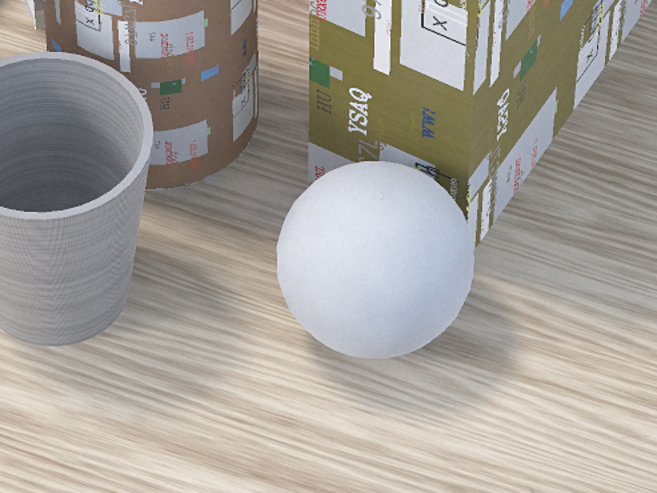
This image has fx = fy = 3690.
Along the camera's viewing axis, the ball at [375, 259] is 4 ft out.
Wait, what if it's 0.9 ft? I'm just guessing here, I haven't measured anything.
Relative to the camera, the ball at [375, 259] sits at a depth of 4 ft.
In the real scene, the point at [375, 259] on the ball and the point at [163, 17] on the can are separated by 0.4 ft, point to point.
